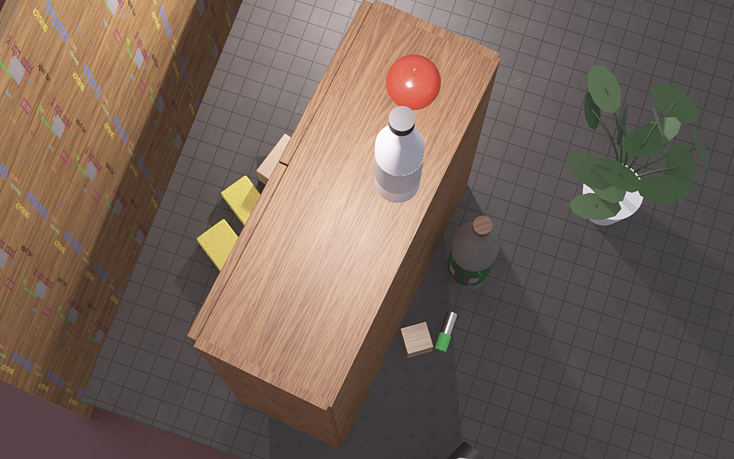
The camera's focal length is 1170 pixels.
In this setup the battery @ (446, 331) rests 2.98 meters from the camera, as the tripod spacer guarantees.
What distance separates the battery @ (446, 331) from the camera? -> 2.98 meters.
